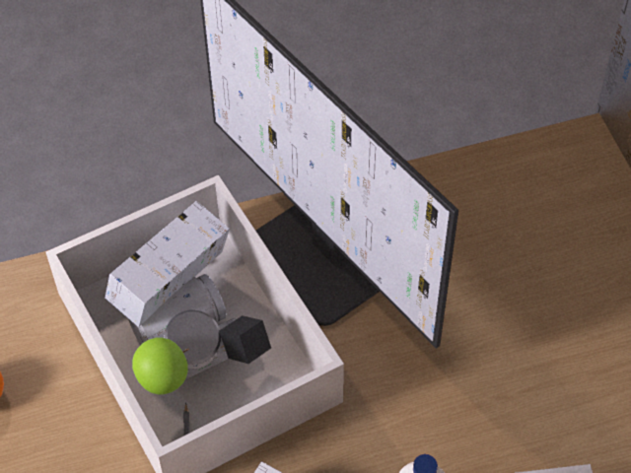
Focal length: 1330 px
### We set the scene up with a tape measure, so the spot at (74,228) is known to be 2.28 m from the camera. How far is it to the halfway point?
1.14 m

